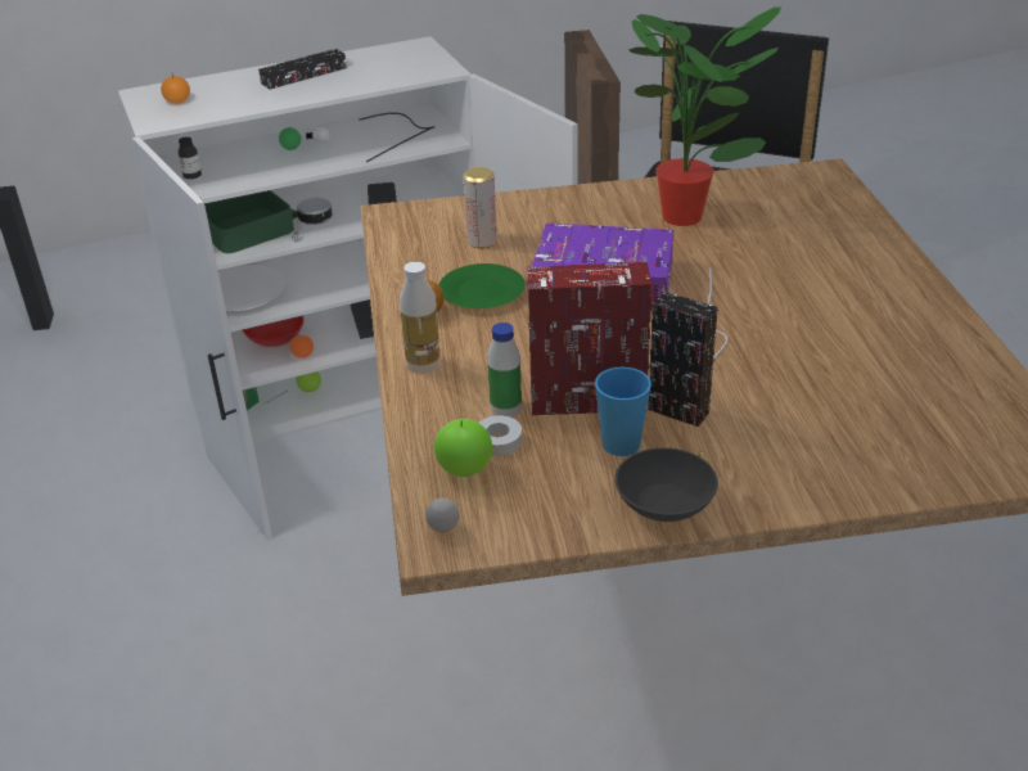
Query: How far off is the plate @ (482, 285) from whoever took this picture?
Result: Approximately 6.5 ft
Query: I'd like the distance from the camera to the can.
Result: Approximately 6.7 ft
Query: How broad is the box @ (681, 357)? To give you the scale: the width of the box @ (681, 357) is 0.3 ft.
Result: 0.3 ft
